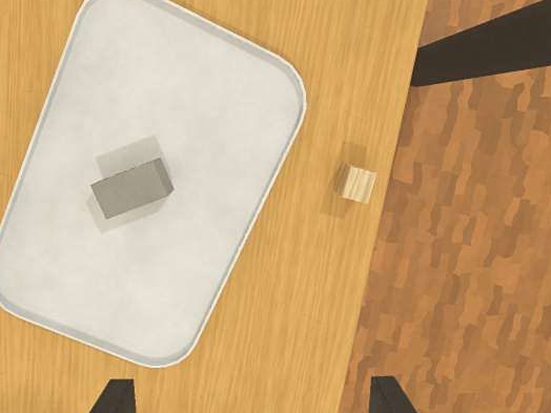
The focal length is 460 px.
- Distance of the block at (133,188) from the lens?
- about 366 mm
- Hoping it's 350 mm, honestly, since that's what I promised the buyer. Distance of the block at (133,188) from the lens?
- about 366 mm
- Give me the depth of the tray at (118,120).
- about 389 mm
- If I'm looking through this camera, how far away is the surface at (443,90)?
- about 1159 mm
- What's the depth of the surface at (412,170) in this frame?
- about 1193 mm
